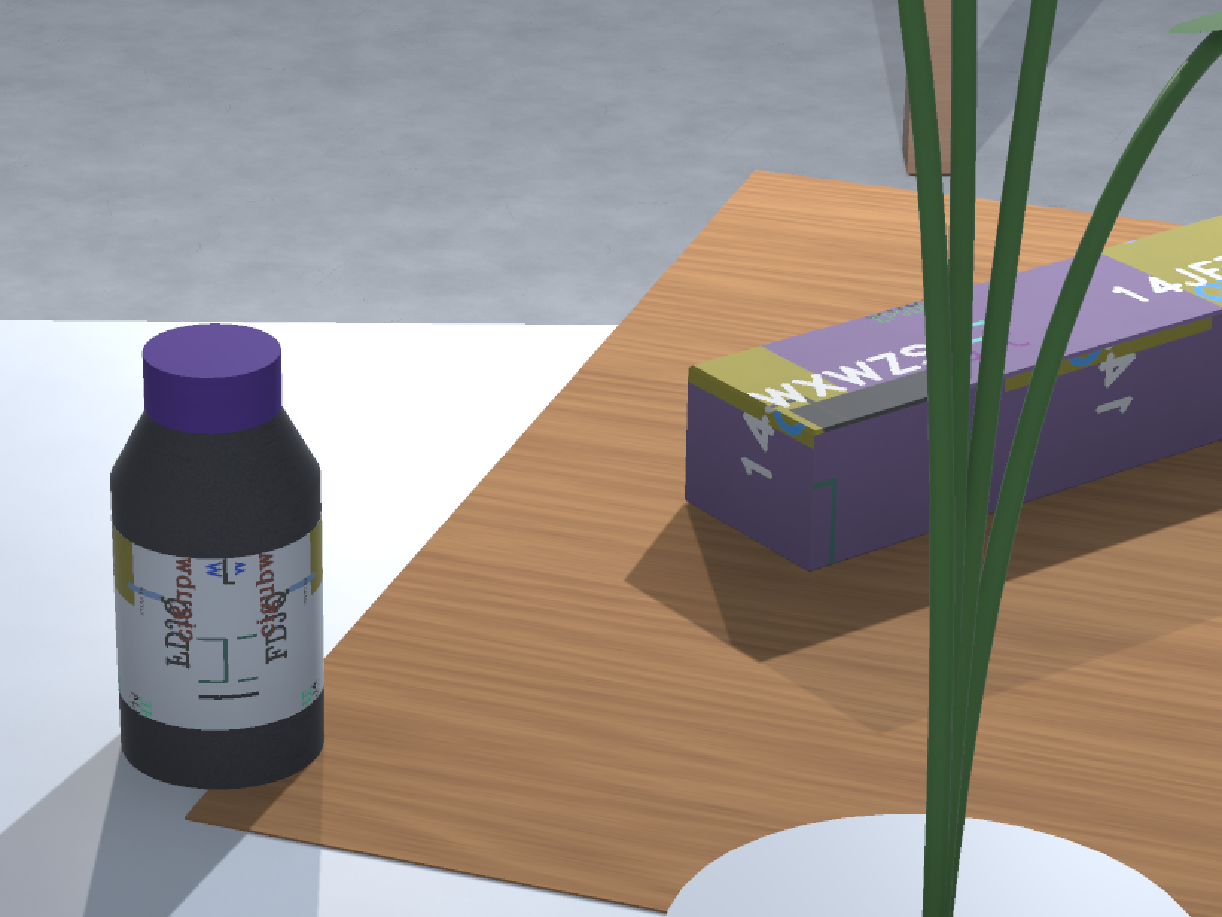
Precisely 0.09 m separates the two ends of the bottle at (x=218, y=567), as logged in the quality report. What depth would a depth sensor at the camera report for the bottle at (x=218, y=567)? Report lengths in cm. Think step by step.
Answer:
Physical size = 9.0 cm, as given
Edges: (212, 323), (222, 789)
Size in pixels = √((222 - 212)² + (789 - 323)²) = 466 px
Focal length ≈ 4080 px
Distance from the camera = focal length × physical size / size in pixels = 4080 × 9.0 / 466 = 78.8 cm
